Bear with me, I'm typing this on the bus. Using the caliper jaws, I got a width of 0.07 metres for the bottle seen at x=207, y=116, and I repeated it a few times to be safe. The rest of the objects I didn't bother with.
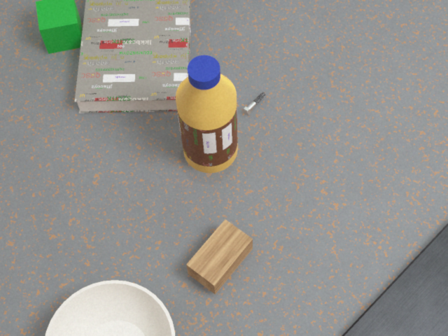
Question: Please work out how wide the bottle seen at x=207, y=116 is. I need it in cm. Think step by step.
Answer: Real size ~ 7.0 cm (given)
Answer: 7.0 cm
